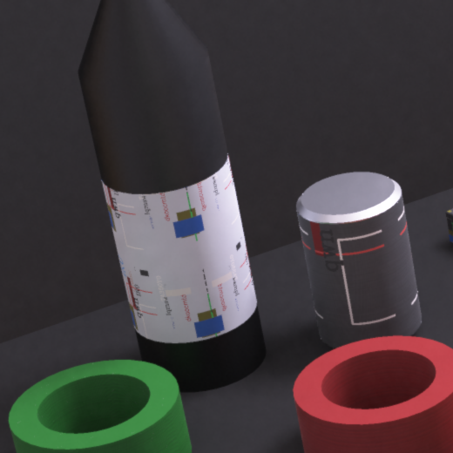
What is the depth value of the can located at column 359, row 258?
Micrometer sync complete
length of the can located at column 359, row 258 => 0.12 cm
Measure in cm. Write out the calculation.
0.12 cm can't be right, so I'll go by the picture.
Physical span ≈ 11.7 cm
Edge pixels: (344, 173), (372, 337)
Span in the image = √((372 - 344)² + (337 - 173)²) = 166 px
Focal length ≈ 2600 px
Distance = focal length × physical span / span in the image = 2600 × 11.7 / 166 = 183.3 cm
